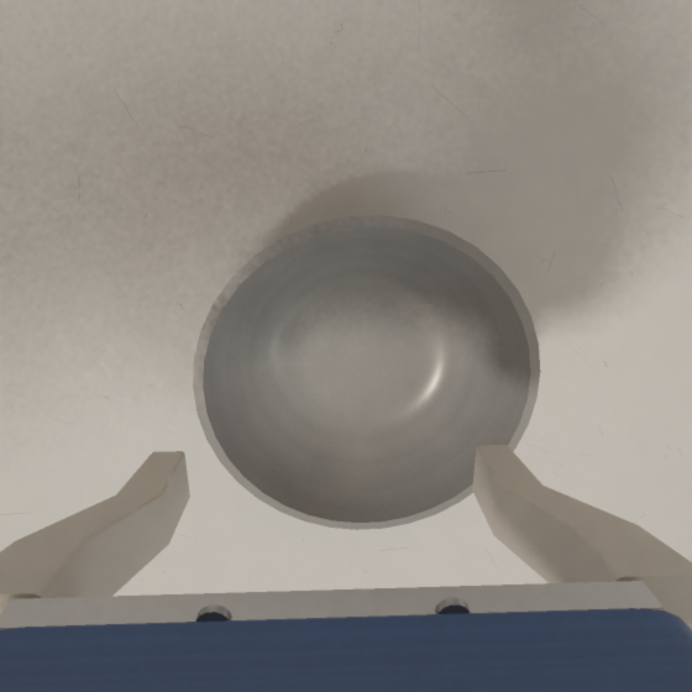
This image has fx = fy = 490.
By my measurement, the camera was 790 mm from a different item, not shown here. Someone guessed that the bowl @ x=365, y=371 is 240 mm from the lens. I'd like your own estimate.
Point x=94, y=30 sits 139 mm from the camera.
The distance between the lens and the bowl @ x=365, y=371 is 177 mm.
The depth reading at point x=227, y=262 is 165 mm.
